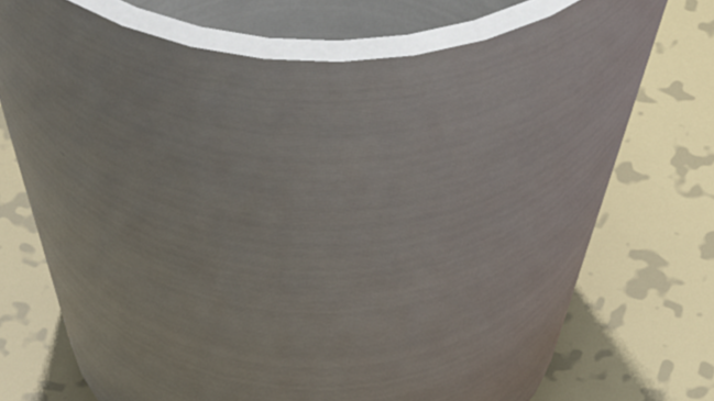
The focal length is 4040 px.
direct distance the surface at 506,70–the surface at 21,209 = 4.5 inches
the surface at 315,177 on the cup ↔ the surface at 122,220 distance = 1.1 inches
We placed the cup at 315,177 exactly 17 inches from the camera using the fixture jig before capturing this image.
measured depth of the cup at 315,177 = 17 inches
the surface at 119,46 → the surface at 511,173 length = 1.9 inches
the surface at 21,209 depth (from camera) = 20.5 inches
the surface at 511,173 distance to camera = 17.4 inches
